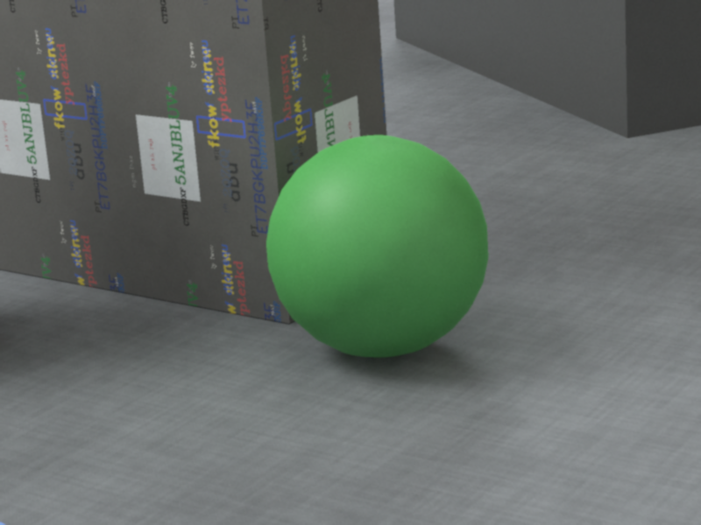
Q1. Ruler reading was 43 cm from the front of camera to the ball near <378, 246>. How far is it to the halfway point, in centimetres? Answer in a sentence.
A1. Going by the figure you gave, it's 21.5cm.

